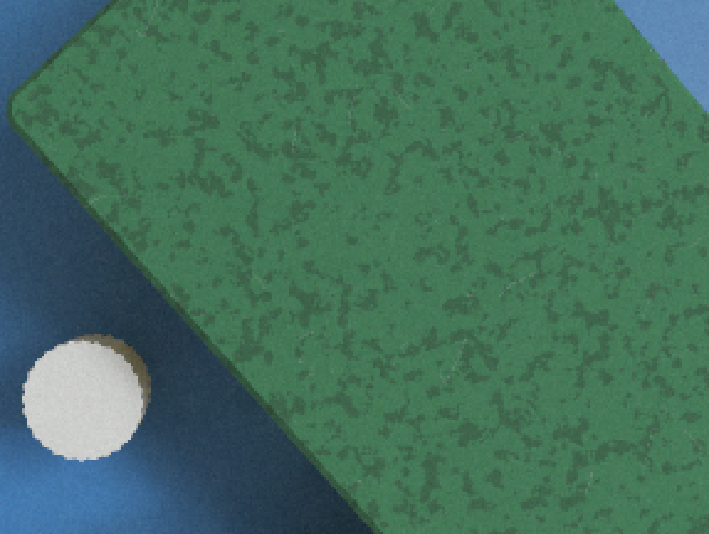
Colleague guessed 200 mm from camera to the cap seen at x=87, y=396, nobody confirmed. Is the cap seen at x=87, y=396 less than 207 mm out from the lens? Yep
